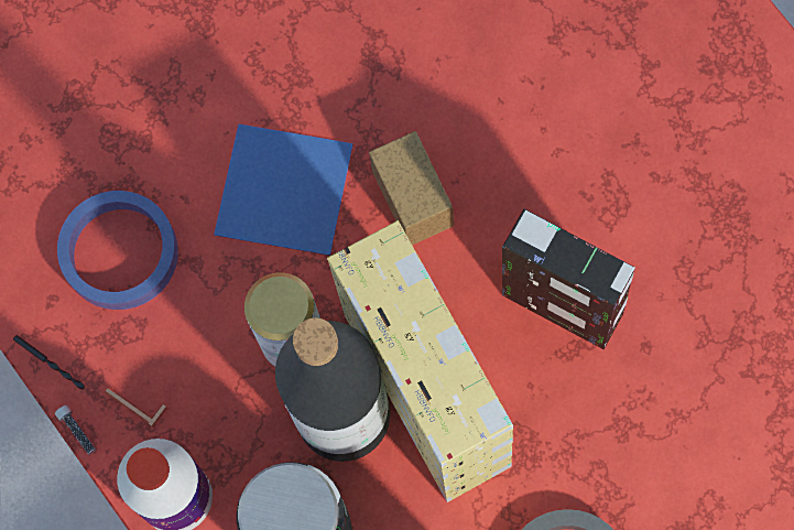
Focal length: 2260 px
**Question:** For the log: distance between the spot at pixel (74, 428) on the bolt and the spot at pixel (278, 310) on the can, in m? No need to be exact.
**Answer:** 0.2 m.

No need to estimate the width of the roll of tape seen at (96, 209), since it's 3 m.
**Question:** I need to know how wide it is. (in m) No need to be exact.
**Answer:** 3 m can't be right. It looks like about 0.1 m.

